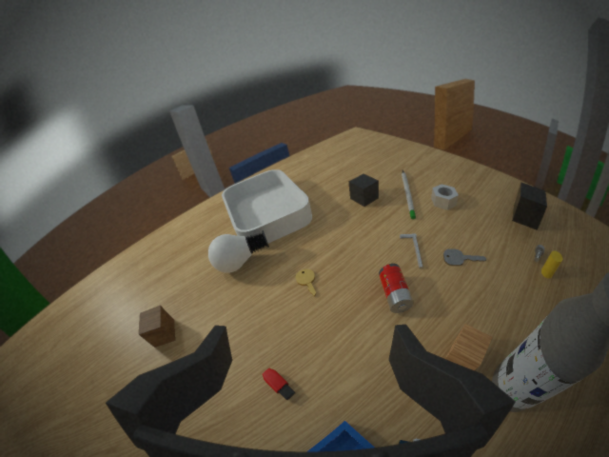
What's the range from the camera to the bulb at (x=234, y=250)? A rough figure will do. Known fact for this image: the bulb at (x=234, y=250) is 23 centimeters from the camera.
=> 23 centimeters
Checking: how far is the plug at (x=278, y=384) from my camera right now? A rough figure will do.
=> 15 centimeters
